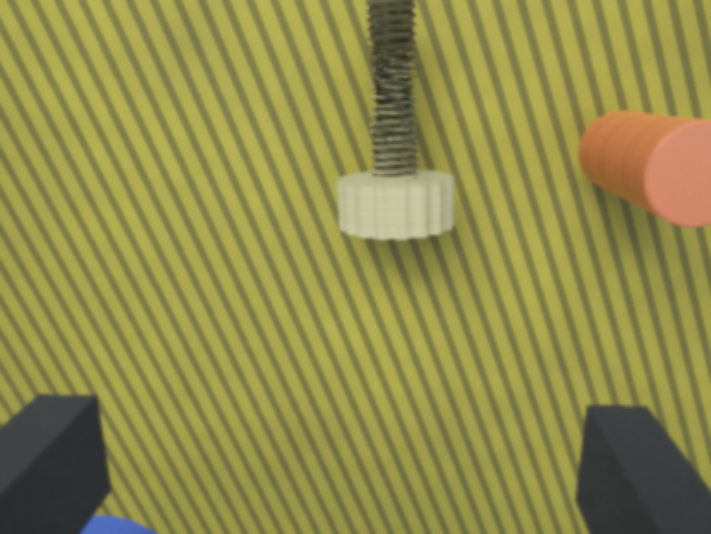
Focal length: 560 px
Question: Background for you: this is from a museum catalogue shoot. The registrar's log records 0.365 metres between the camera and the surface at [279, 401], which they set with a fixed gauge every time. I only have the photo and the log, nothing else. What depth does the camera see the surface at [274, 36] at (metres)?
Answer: approximately 0.298 metres

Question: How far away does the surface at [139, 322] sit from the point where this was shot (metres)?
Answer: approximately 0.357 metres

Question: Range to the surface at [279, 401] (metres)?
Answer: 0.365 metres

